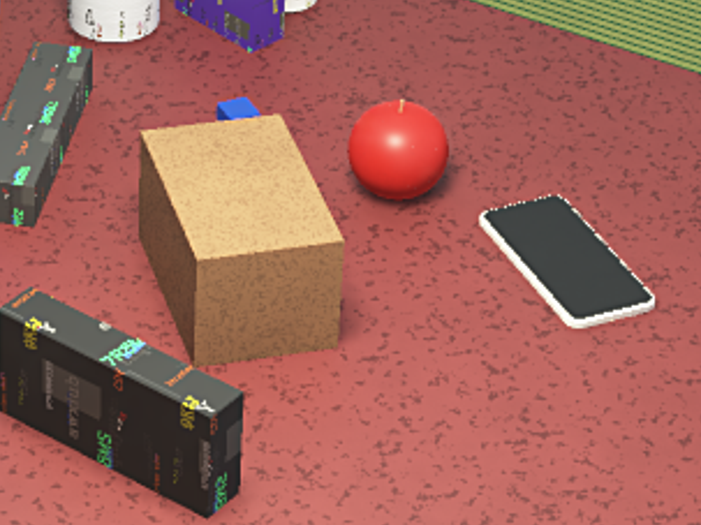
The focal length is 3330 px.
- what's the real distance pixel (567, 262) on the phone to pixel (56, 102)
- 42 cm
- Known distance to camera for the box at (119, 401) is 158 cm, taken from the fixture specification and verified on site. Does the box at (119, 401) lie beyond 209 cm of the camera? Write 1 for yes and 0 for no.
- 0
